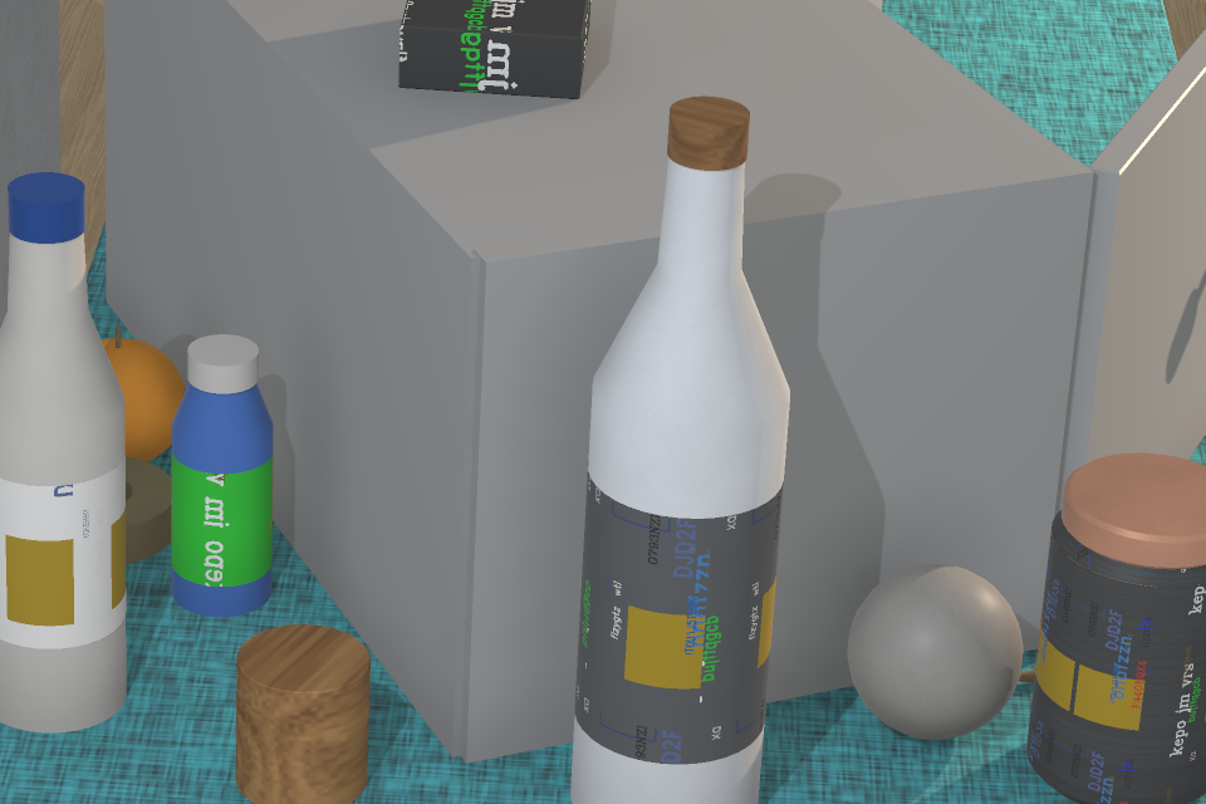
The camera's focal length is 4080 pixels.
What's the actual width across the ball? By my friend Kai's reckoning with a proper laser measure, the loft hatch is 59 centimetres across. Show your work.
Distance from the camera: about 167.5 cm
Endpoints: (873, 712), (997, 589)
Span in pixels = sqrt((997 - 873)^2 + (712 - 589)^2) = 175 px
Actual span = distance from the camera * span in pixels / focal length = 167.5 * 175 / 4080 = 7.2 cm
